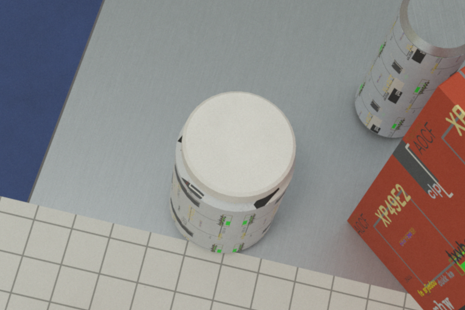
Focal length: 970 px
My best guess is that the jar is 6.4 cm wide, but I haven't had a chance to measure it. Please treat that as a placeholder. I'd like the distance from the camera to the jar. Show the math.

Physical span ≈ 7.1 cm
Opposite edges: (173, 164), (290, 179)
Apparent span = √((290 - 173)² + (179 - 164)²) = 118 px
Distance from the camera = focal length × physical span / apparent span = 970 × 7.1 / 118 = 58.4 cm
